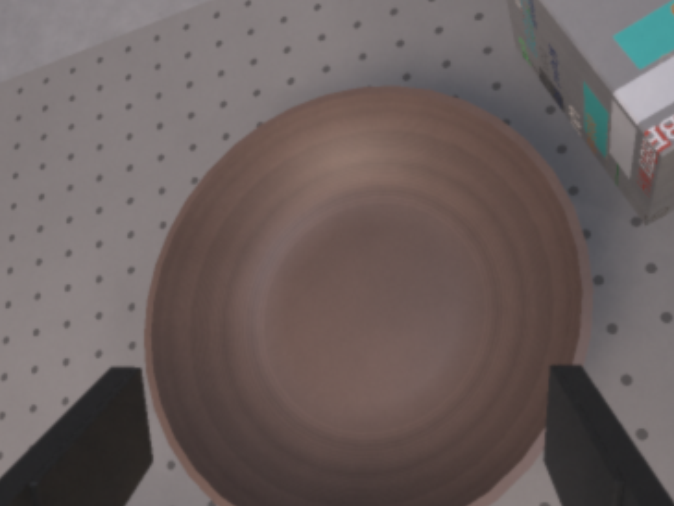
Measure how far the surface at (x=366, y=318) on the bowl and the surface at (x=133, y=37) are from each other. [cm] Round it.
20

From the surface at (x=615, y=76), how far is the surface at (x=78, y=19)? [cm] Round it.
181

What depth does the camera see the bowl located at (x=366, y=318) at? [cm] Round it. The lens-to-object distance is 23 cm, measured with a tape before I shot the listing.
23

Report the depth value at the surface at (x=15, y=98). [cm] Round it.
35

